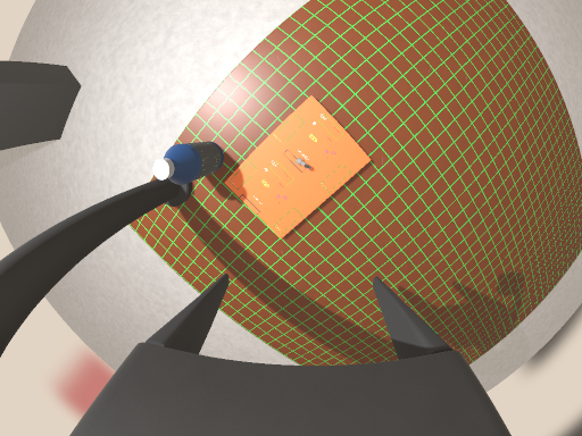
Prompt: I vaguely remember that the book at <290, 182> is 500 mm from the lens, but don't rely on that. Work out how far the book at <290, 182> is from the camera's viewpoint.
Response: It's 438 mm away.

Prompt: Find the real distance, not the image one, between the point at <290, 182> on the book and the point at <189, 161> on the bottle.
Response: The distance is about 189 mm.

